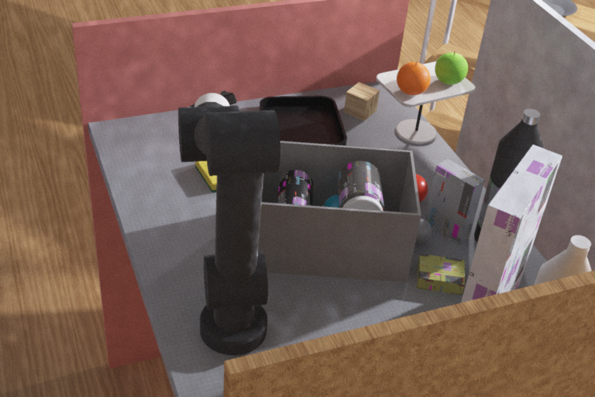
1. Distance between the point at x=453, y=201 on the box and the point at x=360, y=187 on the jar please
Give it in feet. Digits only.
0.7
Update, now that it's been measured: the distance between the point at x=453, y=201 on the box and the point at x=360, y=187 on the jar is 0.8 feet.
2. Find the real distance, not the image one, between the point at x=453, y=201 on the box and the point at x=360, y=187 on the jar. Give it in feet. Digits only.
0.8
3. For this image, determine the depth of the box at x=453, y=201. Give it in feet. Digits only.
6.1
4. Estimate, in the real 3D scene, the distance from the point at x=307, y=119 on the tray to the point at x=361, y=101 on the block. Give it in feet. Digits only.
0.5
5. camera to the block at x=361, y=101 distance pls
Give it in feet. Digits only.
7.4
